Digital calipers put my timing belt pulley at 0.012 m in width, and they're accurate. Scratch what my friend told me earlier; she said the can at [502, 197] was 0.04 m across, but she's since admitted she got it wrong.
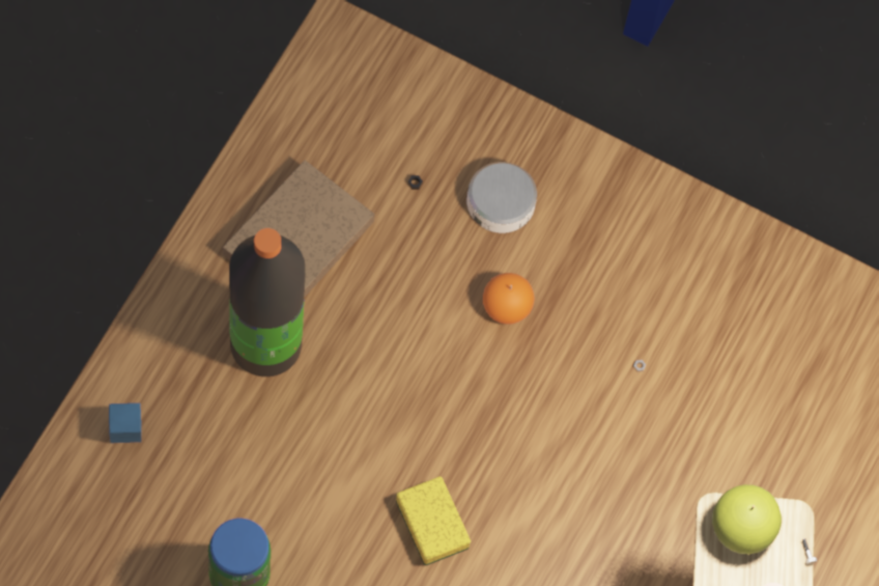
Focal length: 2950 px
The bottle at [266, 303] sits 3.37 m from the camera.
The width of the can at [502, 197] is 0.08 m.
